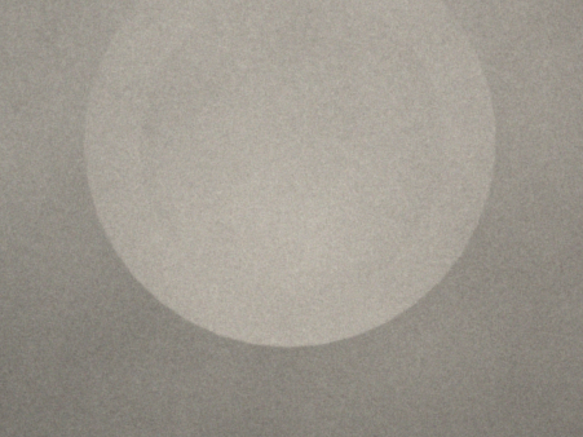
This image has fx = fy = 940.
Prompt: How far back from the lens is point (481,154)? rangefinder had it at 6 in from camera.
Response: 6 in

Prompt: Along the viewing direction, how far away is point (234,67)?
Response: 6 in

